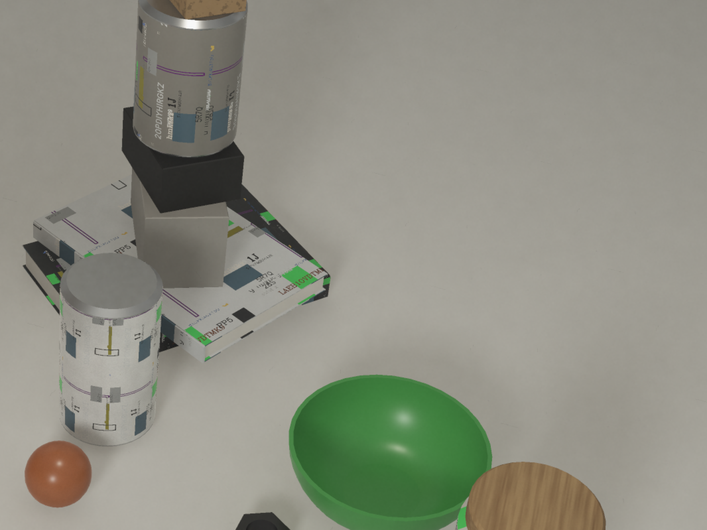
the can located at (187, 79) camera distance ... 1.03 metres.
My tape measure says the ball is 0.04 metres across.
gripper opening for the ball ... 0.04 metres.
